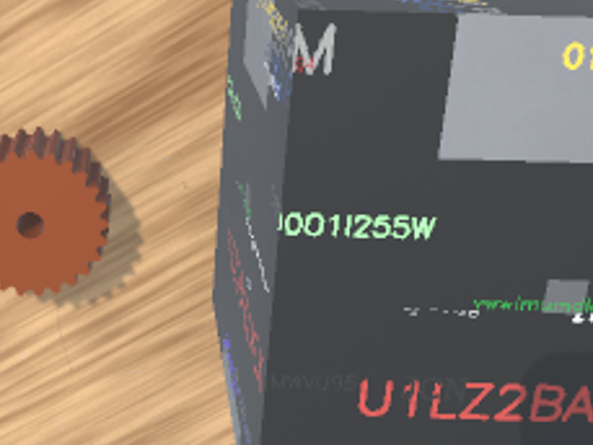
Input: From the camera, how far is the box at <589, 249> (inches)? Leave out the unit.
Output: 6.4
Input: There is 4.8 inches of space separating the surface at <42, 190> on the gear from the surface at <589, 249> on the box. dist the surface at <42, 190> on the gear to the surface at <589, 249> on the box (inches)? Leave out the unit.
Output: 4.8
